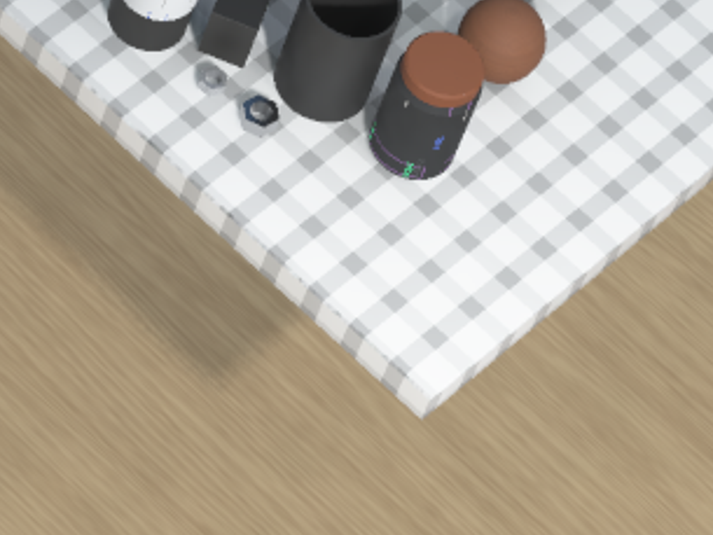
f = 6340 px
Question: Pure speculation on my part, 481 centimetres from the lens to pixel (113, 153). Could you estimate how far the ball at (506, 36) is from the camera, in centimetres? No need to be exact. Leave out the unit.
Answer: 467

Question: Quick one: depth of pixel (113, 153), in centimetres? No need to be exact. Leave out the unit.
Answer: 545

